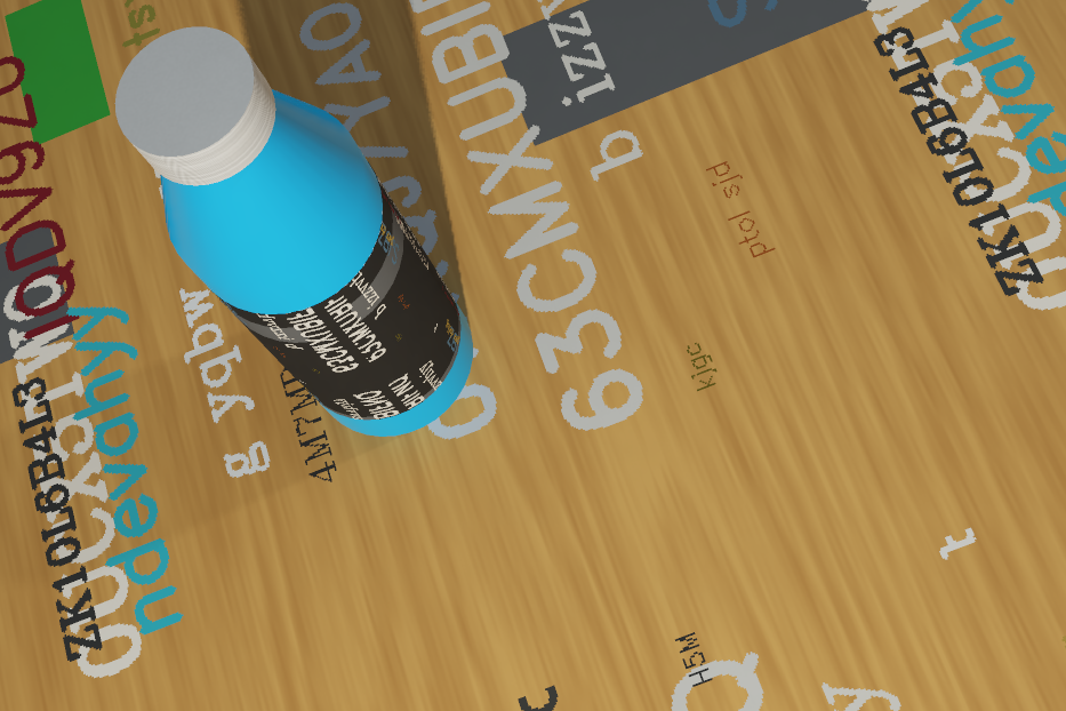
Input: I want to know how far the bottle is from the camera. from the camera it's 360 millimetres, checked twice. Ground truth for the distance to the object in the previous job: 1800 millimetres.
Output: 360 millimetres.
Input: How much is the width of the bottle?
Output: About 45 millimetres.
